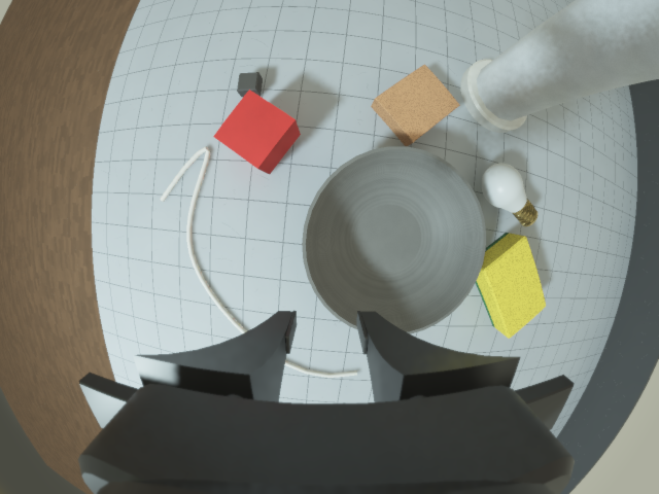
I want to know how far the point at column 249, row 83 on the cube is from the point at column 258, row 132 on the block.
Approximately 7.1 cm
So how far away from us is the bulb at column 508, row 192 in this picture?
Approximately 22.2 cm
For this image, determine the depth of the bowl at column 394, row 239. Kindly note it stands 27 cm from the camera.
27 cm
